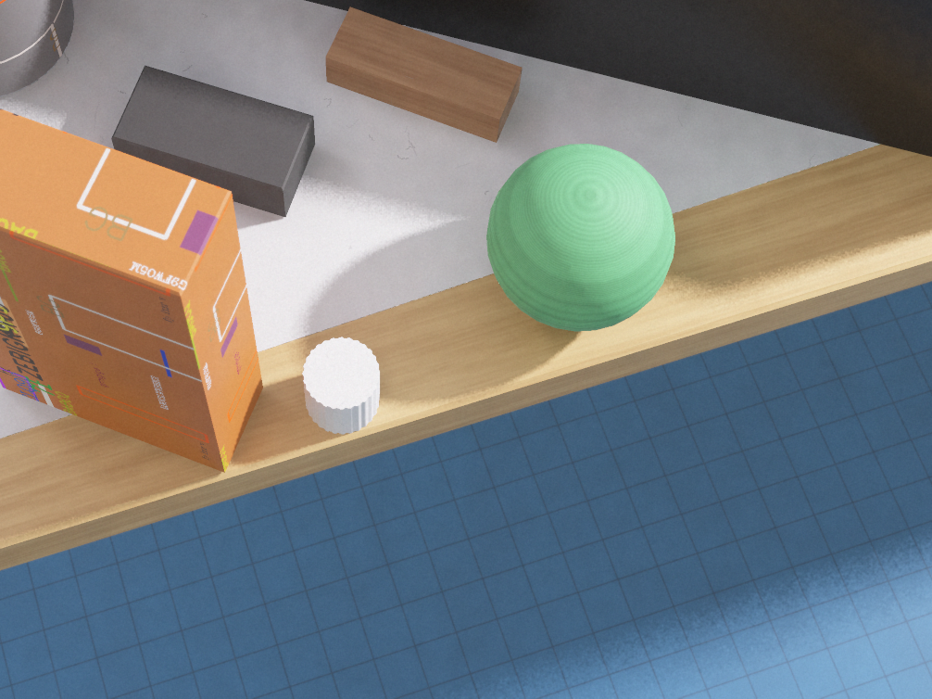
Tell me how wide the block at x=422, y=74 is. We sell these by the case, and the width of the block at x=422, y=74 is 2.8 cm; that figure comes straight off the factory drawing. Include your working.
Actual size: about 2.8 cm, as given
There's nothing to calculate: the width is 2.8 cm.
